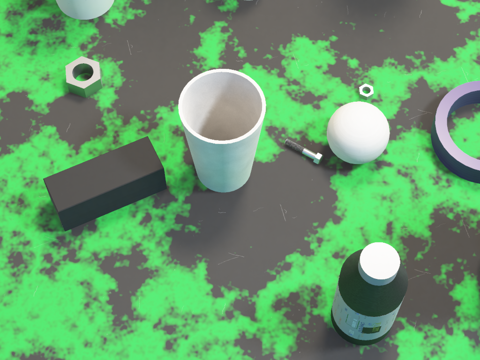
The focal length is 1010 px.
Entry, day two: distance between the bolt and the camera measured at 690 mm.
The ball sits 658 mm from the camera.
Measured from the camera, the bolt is 690 mm away.
